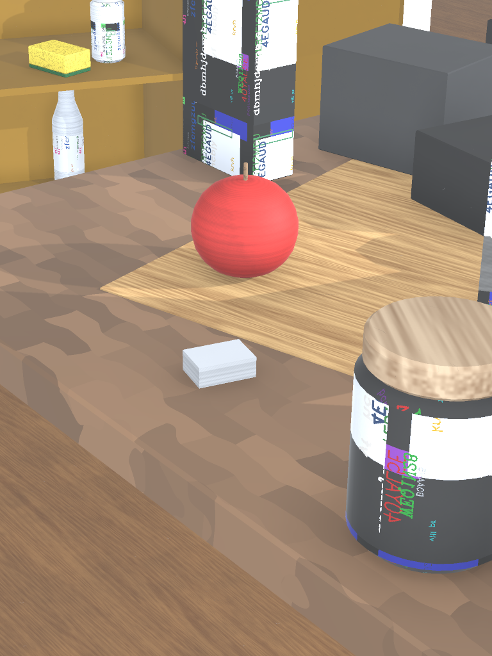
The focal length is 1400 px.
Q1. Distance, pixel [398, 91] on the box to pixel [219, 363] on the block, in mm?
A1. 338 mm.

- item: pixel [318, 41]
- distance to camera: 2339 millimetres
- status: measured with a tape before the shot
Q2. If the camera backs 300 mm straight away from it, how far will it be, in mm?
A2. 2639 mm.

